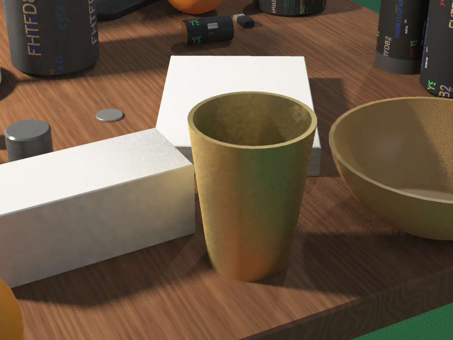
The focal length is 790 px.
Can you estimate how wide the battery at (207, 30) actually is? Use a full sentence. The battery at (207, 30) has a width of 2.5 cm.
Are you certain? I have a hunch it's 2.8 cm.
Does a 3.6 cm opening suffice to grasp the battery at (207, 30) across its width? yes
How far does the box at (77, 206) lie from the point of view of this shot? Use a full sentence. The depth of the box at (77, 206) is 46.3 cm.
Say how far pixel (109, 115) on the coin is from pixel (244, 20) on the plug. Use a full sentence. Measured point to point, pixel (109, 115) on the coin and pixel (244, 20) on the plug are 25 cm apart.
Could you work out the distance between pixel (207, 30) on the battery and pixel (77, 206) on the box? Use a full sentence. As the crow flies, pixel (207, 30) on the battery to pixel (77, 206) on the box is 38.2 cm.
